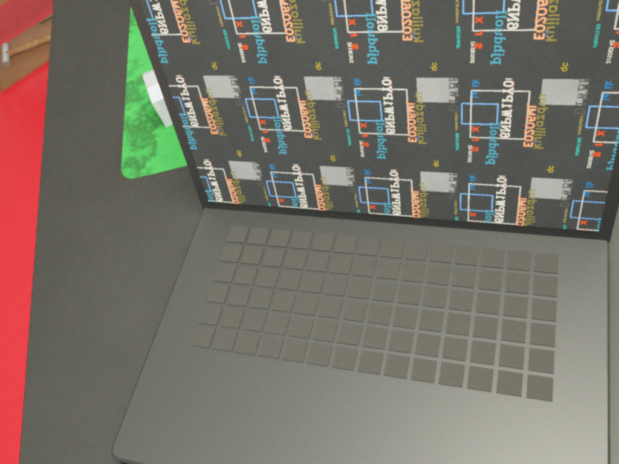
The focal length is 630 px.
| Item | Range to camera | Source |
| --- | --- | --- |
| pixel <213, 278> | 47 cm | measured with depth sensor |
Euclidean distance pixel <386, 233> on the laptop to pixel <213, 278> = 13 cm
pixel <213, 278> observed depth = 47 cm
